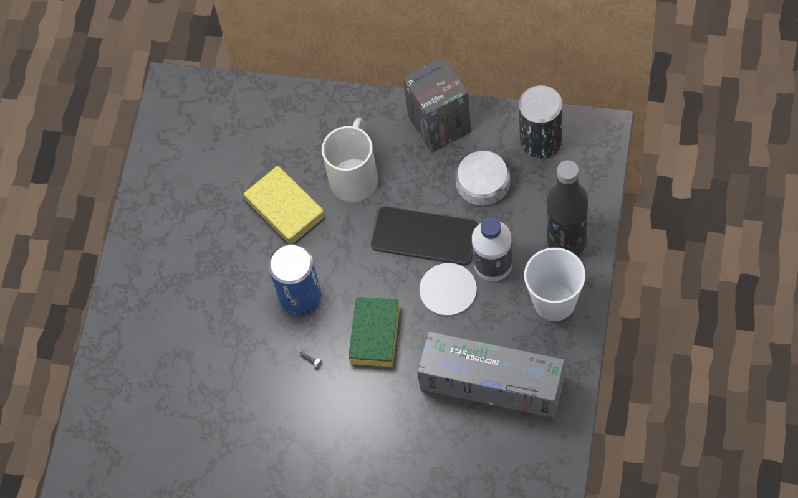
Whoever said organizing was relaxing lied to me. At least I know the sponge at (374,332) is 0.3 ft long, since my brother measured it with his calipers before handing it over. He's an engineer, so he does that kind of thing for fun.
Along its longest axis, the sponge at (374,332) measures 0.3 ft.
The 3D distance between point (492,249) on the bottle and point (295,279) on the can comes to 0.8 ft.
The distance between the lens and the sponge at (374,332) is 8 ft.
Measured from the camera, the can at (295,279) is 7.9 ft away.
